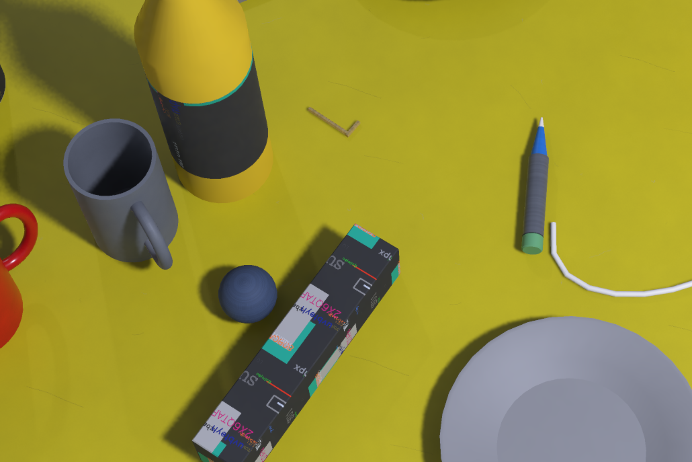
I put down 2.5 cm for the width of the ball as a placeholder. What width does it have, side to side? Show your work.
Depth ≈ 114.9 cm
Endpoints: (218, 294), (276, 294)
Apparent span = 276 − 218 = 58 px
Focal length ≈ 1590 px
Real span = depth × apparent span / focal length = 114.9 × 58 / 1590 = 4.2 cm
